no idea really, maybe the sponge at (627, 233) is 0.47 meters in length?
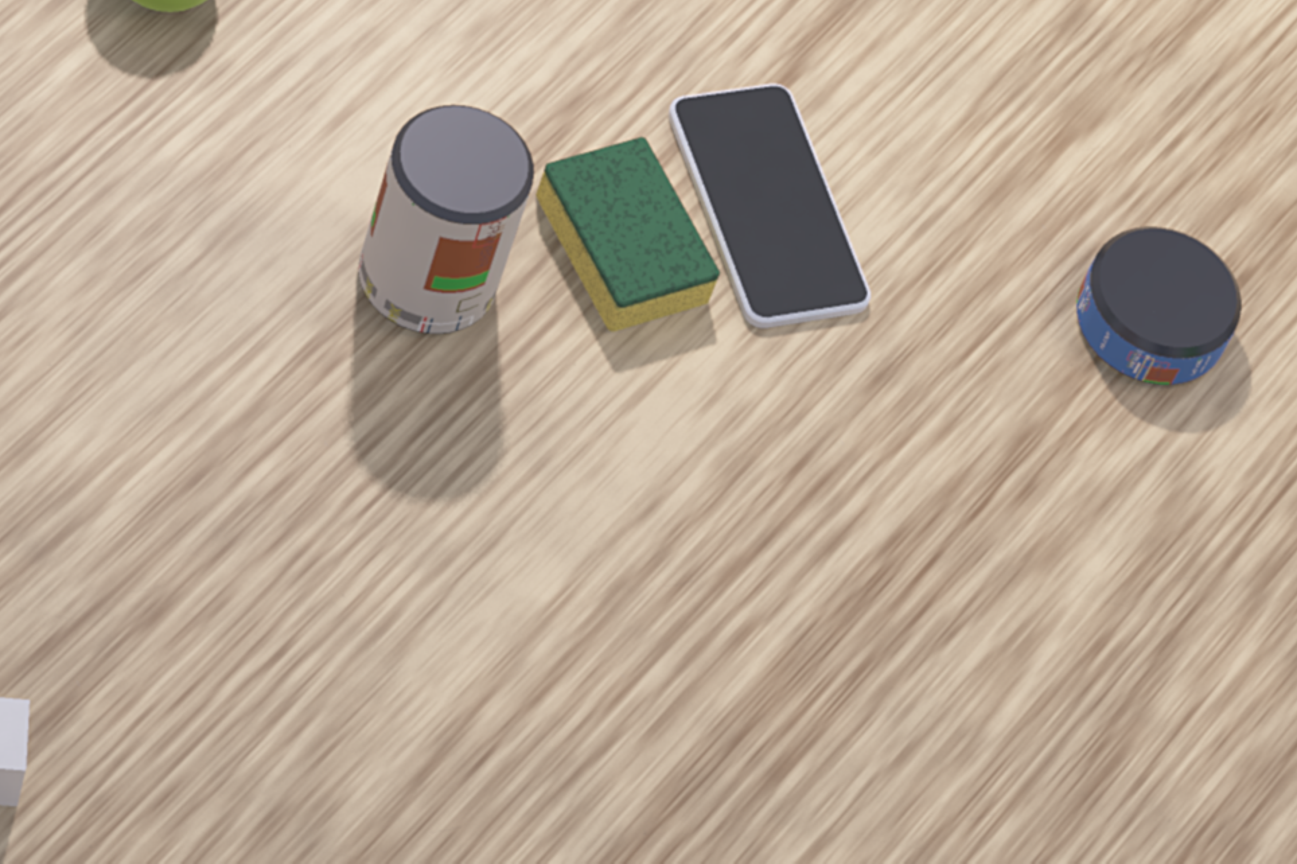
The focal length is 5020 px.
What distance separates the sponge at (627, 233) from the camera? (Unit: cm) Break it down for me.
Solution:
True span ≈ 10.0 cm
Opposite edges: (584, 152), (671, 314)
Span in pixels = sqrt((671 - 584)^2 + (314 - 152)^2) = 184 px
Depth = focal length * true span / span in pixels = 5020 * 10.0 / 184 = 272.8 cm
